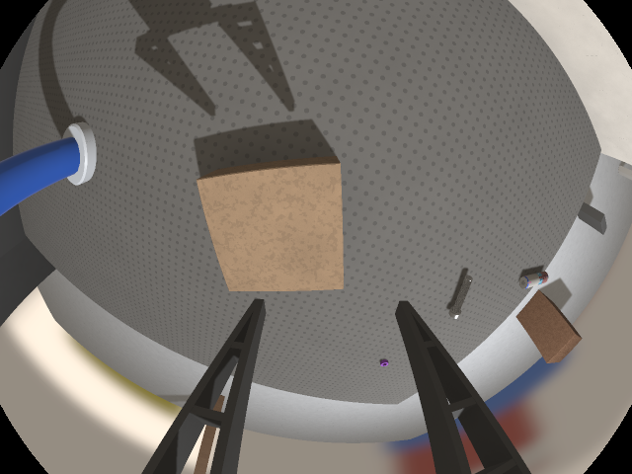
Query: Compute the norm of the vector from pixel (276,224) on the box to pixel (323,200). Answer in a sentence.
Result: The distance is about 41 mm.
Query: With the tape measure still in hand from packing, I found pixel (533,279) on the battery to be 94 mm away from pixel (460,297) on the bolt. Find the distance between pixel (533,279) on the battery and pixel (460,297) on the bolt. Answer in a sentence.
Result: It's 94 mm.
